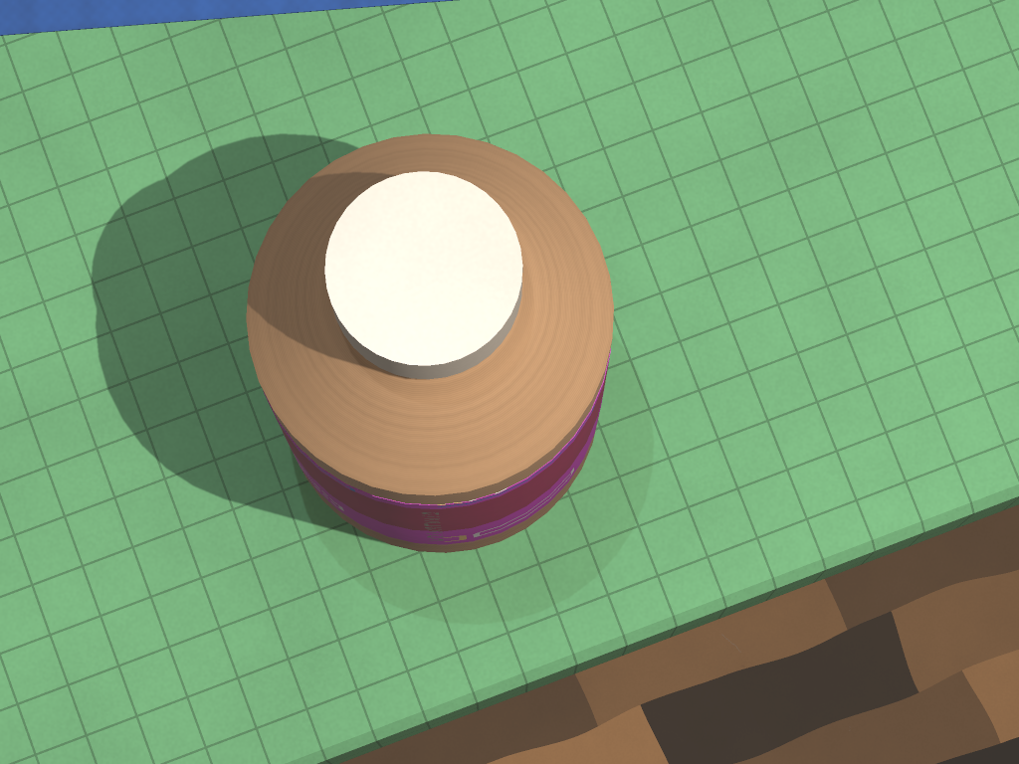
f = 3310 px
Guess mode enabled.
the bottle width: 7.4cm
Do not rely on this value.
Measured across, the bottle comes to 5.9cm.
